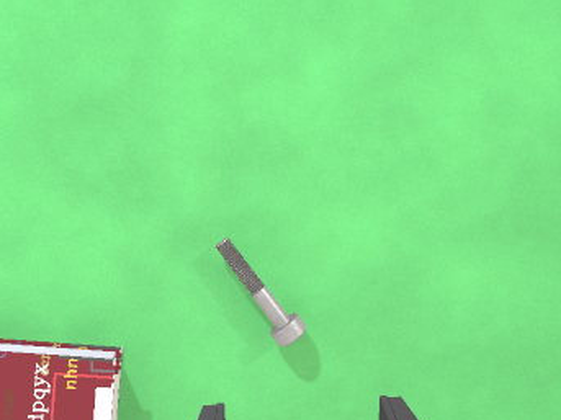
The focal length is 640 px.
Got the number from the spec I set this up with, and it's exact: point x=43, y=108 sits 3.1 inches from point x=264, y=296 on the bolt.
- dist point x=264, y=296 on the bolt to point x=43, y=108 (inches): 3.1
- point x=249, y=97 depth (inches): 6.9
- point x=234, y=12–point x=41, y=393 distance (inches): 4.5
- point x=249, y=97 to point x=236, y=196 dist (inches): 1.1
